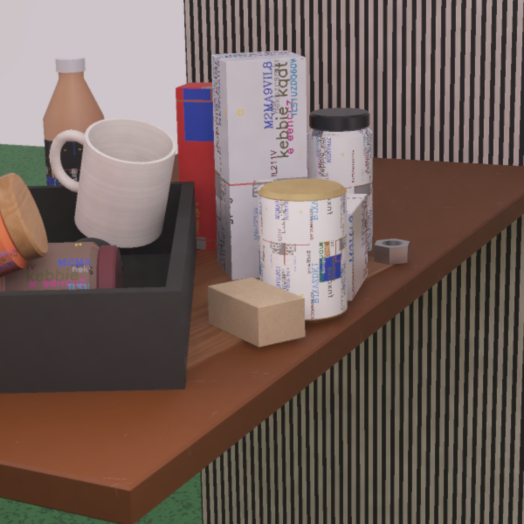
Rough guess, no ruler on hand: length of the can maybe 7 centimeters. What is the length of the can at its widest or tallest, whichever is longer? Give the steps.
Distance ≈ 109.4 cm
Endpoints: (301, 178), (303, 297)
Span in the image = √((303 - 301)² + (297 - 178)²) = 119 px
Focal length ≈ 1310 px
Actual span = distance · span in the image / focal length = 109.4 · 119 / 1310 = 9.9 cm
